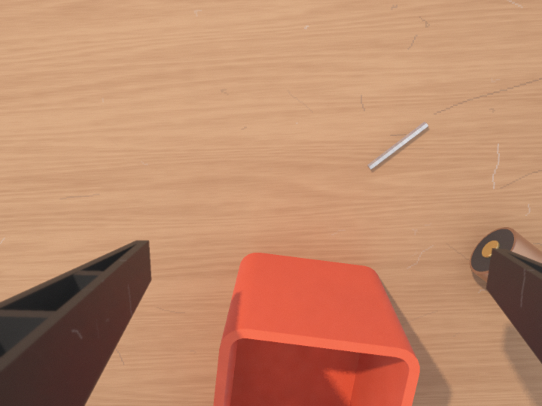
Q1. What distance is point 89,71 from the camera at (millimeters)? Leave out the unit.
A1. 208

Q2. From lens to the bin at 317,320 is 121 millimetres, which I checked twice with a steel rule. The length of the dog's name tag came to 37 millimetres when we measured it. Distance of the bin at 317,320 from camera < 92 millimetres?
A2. no

